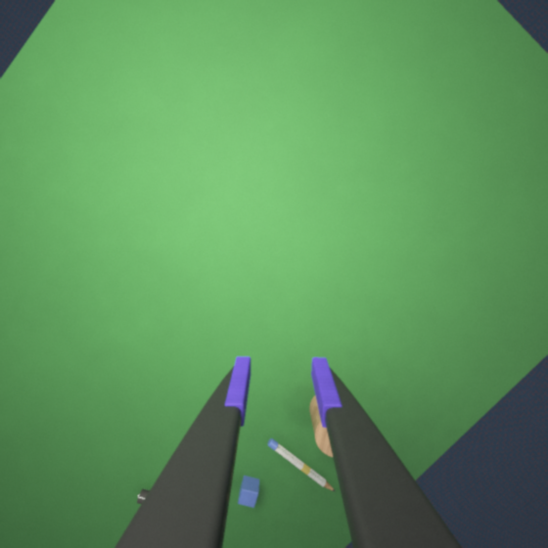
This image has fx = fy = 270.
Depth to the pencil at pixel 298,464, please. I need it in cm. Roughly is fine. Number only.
33
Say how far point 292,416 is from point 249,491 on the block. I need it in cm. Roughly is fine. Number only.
10
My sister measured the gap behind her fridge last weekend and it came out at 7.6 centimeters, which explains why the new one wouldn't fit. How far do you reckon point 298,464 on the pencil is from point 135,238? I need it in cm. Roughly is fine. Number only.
33
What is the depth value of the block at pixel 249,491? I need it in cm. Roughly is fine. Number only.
32
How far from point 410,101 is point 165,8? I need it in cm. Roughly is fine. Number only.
27
